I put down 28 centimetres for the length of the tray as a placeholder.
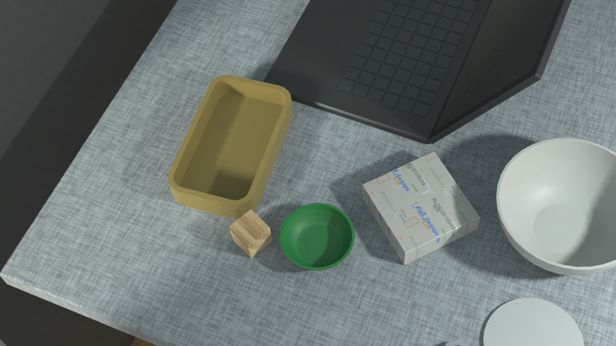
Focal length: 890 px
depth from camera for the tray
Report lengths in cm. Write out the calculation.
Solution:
Actual size ≈ 17.0 cm
Endpoints: (204, 211), (256, 80)
Size in the image = sqrt((256 - 204)^2 + (211 - 80)^2) = 141 px
Depth = focal length * actual size / size in the image = 890 * 17.0 / 141 = 107.3 cm
